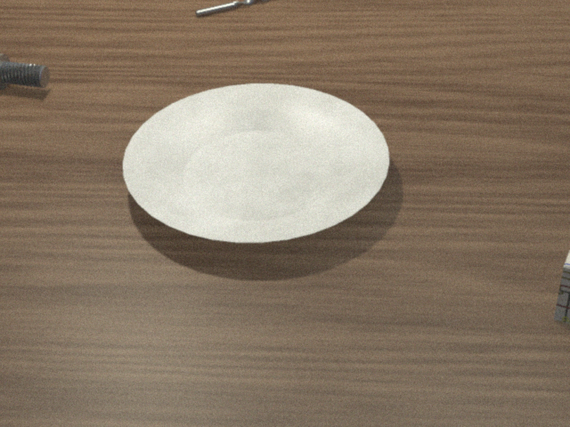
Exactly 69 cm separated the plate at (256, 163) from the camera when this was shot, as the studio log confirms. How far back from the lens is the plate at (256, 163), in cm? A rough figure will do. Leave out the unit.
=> 69
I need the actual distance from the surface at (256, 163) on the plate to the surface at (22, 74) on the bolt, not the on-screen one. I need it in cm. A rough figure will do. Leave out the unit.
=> 18
